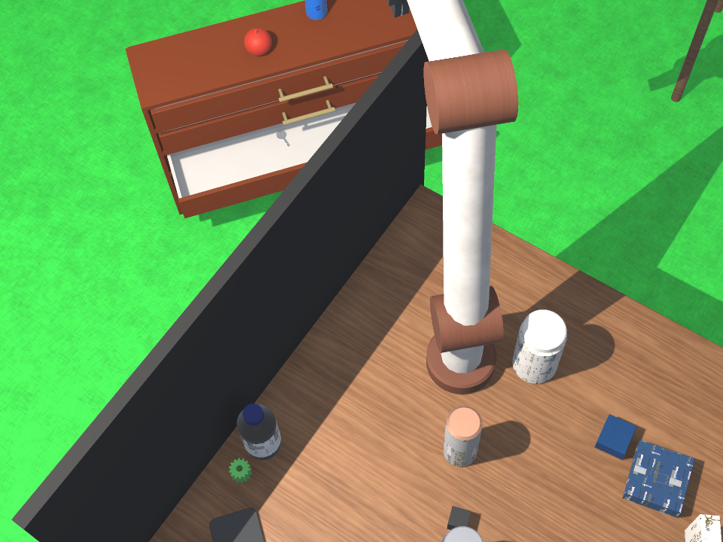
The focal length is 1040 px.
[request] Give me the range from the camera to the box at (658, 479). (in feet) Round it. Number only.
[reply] 5
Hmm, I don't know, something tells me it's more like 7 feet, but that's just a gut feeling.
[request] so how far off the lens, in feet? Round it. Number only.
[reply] 5
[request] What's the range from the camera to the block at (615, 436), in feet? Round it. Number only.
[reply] 5
